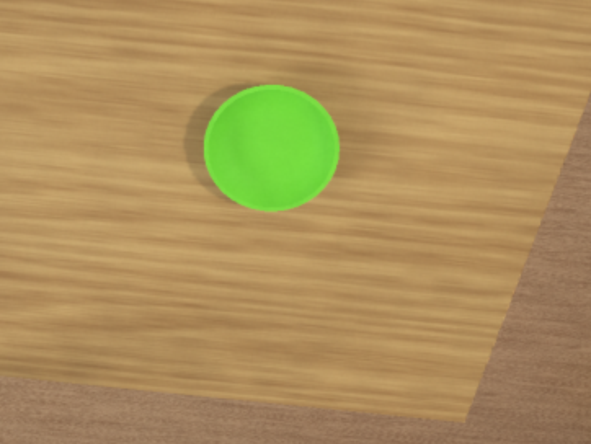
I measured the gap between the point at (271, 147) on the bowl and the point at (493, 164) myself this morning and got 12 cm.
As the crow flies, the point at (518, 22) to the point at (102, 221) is 24.3 cm.
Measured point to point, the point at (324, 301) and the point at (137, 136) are 15 cm apart.
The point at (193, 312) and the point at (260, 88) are 15.5 cm apart.
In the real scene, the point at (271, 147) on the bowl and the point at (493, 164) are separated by 12 cm, point to point.
